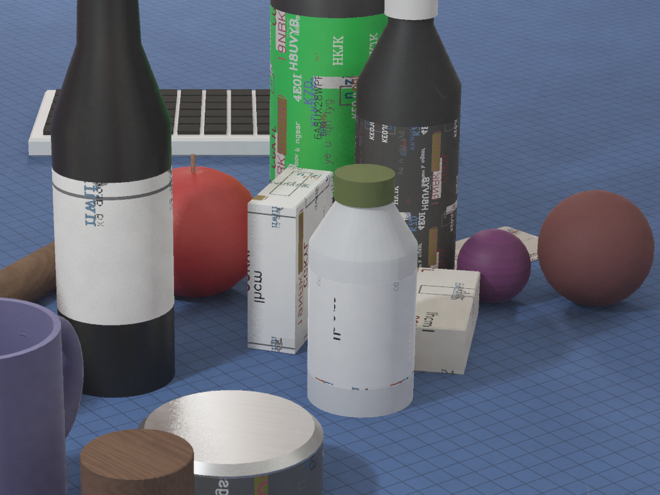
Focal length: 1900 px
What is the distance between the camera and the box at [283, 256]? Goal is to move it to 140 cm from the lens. 100.6 cm
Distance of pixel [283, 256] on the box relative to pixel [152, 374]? 9.5 cm
